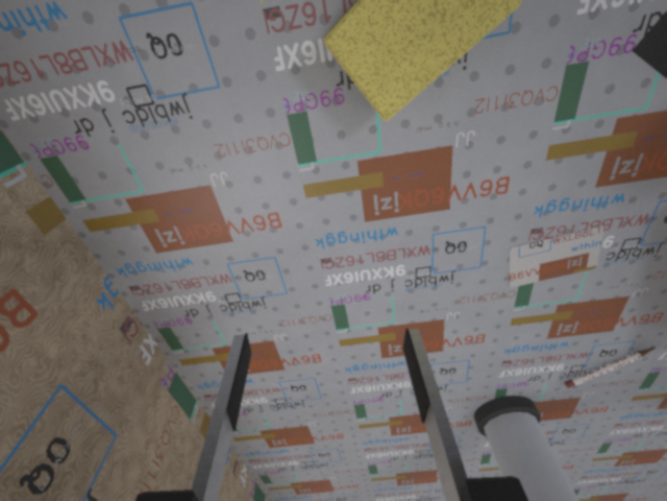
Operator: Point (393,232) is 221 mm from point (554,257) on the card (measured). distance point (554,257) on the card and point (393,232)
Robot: 221 mm
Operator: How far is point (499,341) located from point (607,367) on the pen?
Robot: I get 209 mm.
